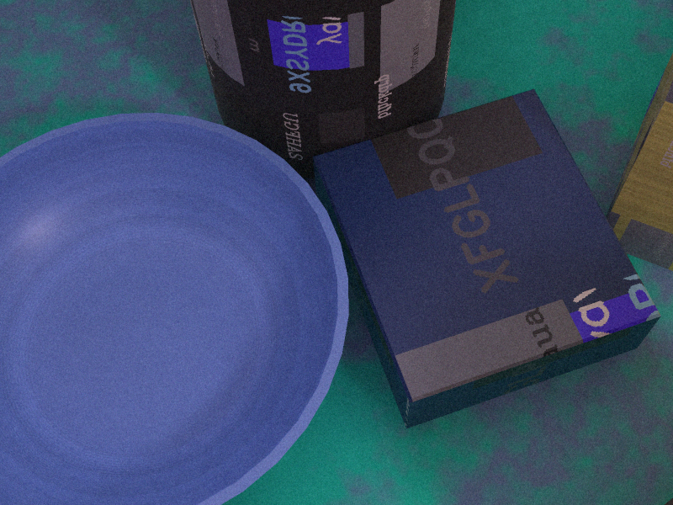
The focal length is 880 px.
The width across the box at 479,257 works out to 8cm.
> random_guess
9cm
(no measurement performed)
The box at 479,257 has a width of 8cm.
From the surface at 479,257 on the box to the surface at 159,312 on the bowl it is 10cm.
